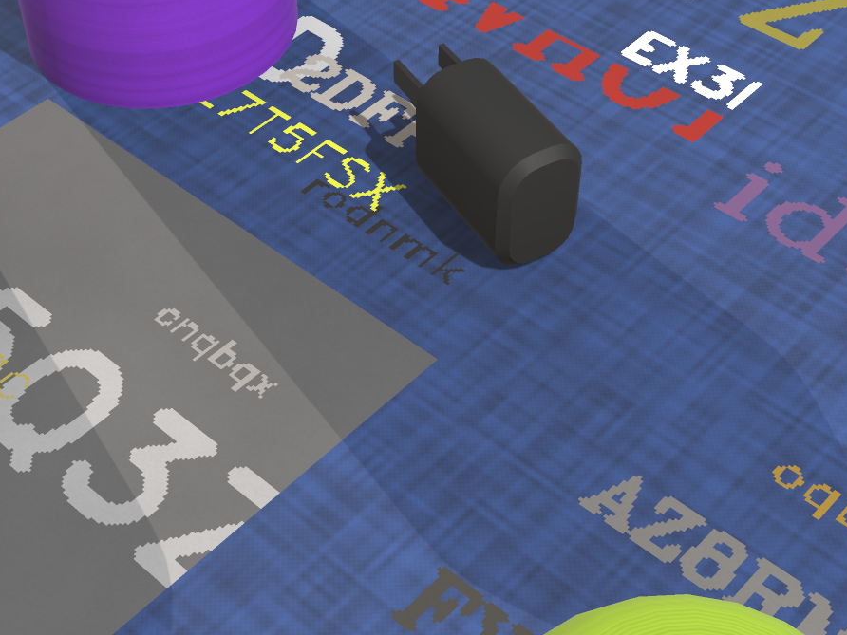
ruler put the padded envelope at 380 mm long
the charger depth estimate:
335 mm
